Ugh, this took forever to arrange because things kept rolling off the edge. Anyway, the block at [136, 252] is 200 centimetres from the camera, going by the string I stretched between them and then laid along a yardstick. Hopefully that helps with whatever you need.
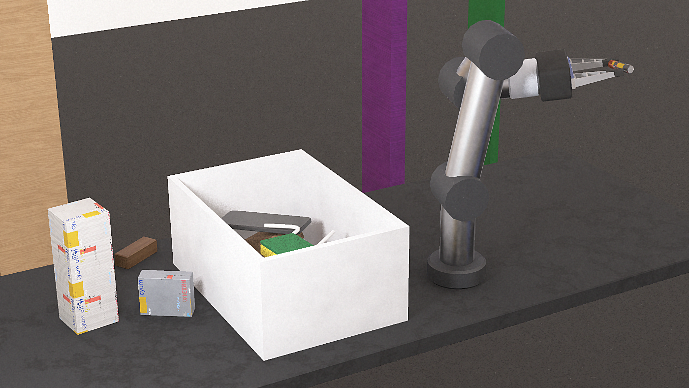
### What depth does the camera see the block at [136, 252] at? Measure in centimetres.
200

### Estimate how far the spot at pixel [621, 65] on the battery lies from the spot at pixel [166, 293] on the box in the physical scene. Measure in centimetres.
76

